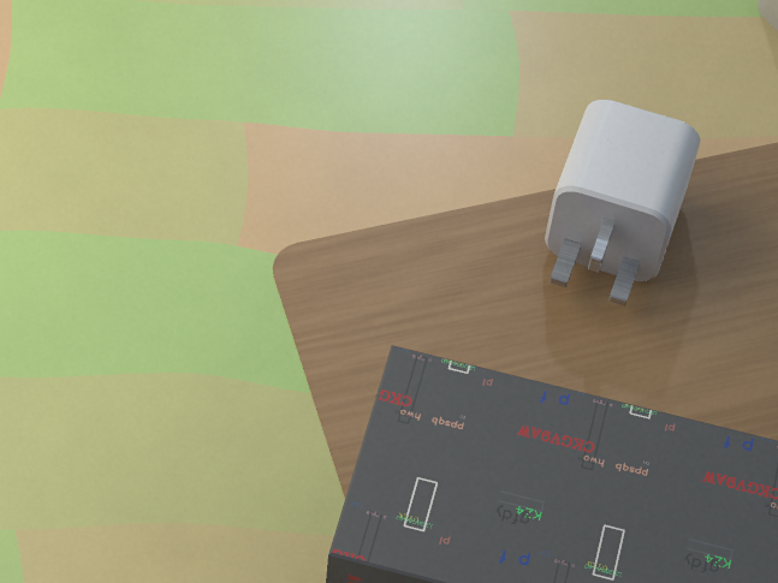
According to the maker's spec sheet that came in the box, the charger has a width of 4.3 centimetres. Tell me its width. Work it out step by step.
Real span ≈ 4.3 cm, as given
So the width is 4.3 cm.
